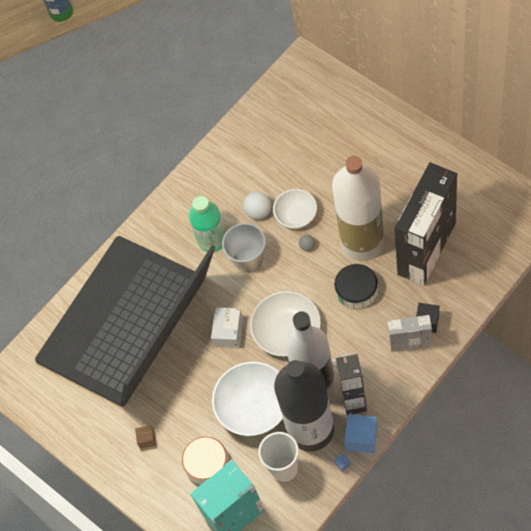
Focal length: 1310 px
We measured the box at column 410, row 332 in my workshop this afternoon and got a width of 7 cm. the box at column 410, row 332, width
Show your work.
Actual size = 7.0 cm (as stated)
No estimate is needed, so the answer is 7.0 cm.
